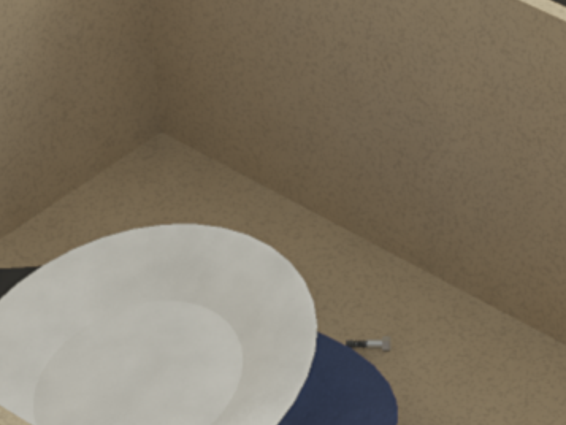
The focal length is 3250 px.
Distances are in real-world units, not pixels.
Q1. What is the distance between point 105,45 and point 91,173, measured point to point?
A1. ~8 cm.

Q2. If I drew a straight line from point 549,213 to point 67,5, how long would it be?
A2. ~31 cm.

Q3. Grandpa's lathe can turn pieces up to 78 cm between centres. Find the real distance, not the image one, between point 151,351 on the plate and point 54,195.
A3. ~27 cm.

